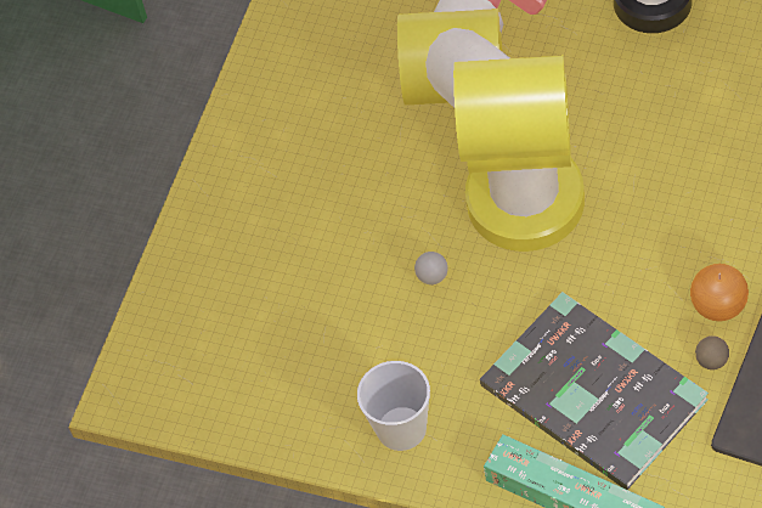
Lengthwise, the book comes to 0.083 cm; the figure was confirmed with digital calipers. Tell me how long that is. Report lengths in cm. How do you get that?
0.083 cm can't be right, so I'll go by the picture.
Depth ≈ 275.4 cm
Edges: (520, 336), (669, 443)
Span in the image = sqrt((669 - 520)^2 + (443 - 336)^2) = 183 px
Focal length ≈ 2370 px
Real span = depth * span in the image / focal length = 275.4 * 183 / 2370 = 21.3 cm
